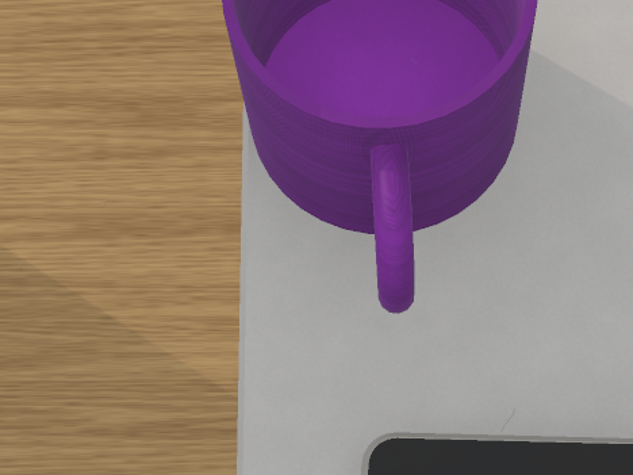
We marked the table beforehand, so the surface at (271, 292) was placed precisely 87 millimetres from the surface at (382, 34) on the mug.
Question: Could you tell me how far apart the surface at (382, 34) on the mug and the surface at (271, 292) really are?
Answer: 87 millimetres

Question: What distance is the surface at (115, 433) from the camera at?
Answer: approximately 1385 millimetres

